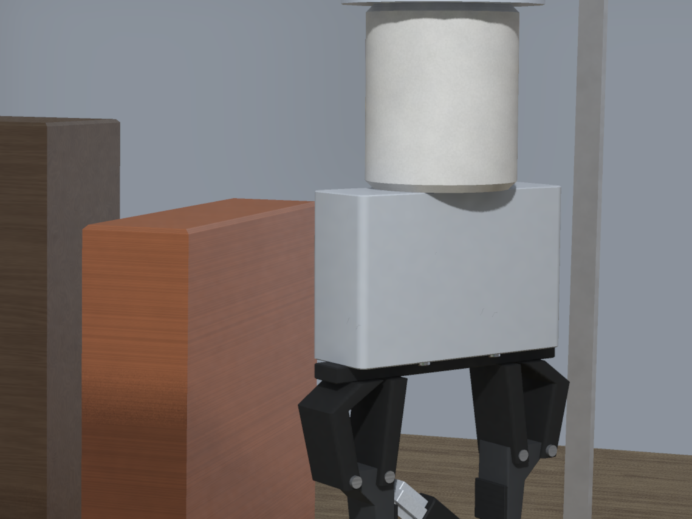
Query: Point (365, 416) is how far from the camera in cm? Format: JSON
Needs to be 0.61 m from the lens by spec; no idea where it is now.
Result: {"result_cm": 68.3}
